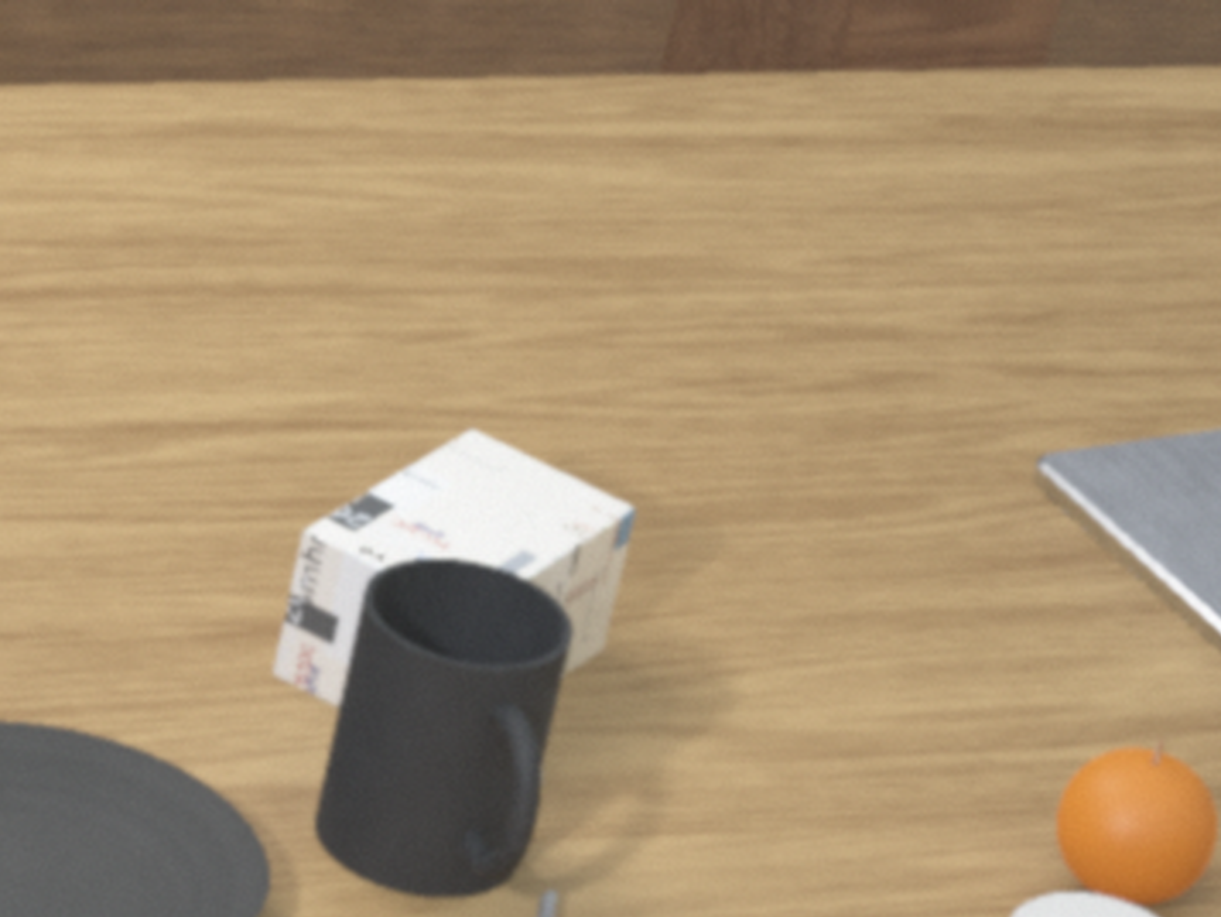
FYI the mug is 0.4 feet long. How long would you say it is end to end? 0.4 feet
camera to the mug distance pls Approx. 9.6 feet
